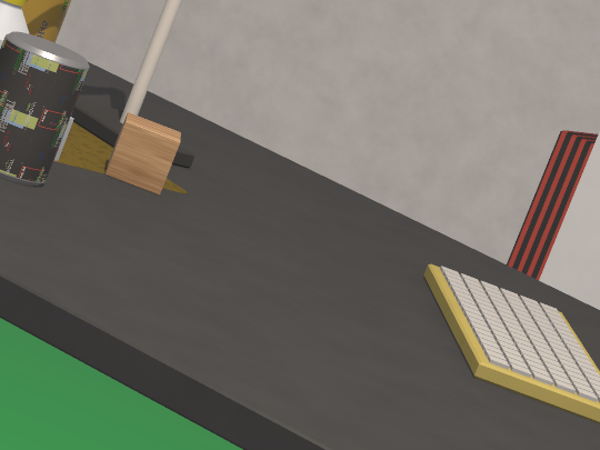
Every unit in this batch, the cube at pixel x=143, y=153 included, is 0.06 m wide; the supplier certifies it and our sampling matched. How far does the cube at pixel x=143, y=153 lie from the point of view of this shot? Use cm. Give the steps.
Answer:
Real size: about 6.0 cm, as given
Opposite edges: (115, 142), (170, 164)
Size in the image = sqrt((170 - 115)^2 + (164 - 142)^2) = 59 px
Focal length: about 3480 px
Distance from the camera = focal length * real size / size in the image = 3480 * 6.0 / 59 = 353.9 cm
